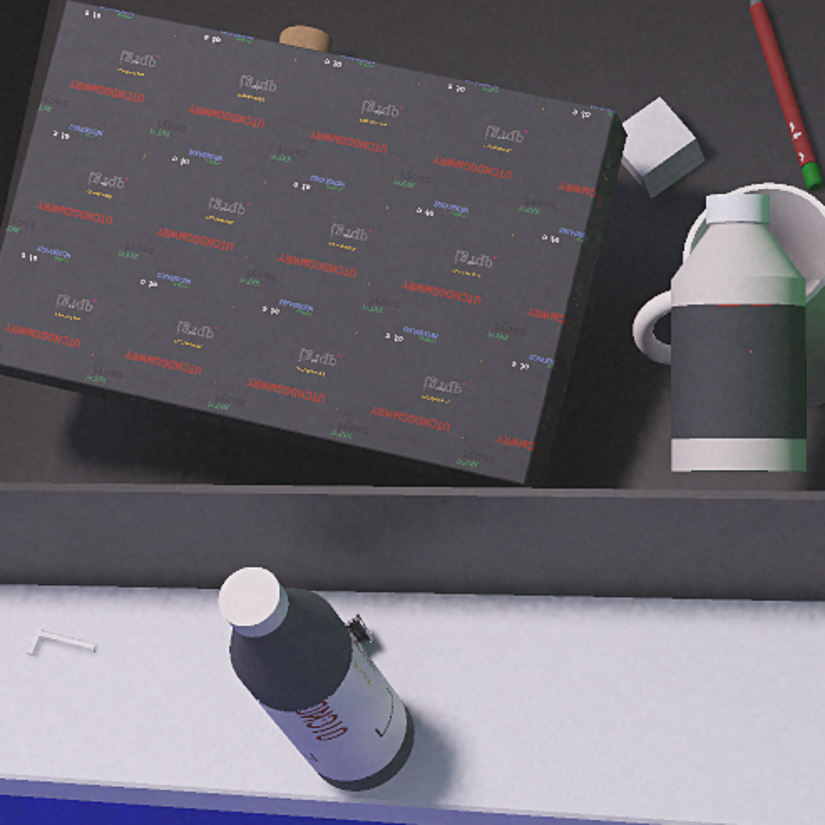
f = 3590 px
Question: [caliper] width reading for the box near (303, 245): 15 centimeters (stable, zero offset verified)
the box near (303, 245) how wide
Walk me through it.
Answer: True size ≈ 15.0 cm (from the question)
No estimate is needed, so the answer is 15.0 cm.
